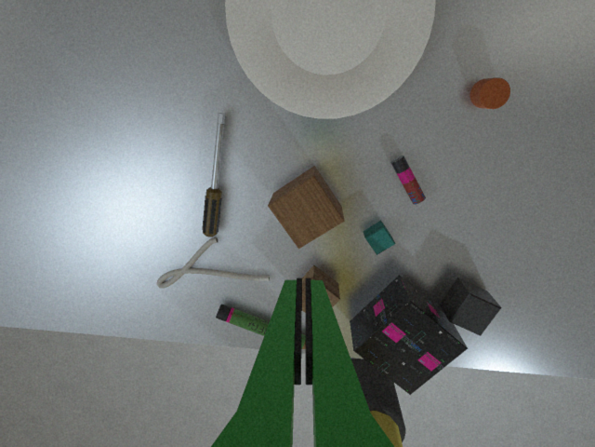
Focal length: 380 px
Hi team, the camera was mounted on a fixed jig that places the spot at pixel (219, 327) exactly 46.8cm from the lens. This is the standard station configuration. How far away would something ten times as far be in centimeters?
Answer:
That would be 468 centimetres.
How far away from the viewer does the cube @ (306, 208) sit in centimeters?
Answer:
That's 35.9 centimetres.
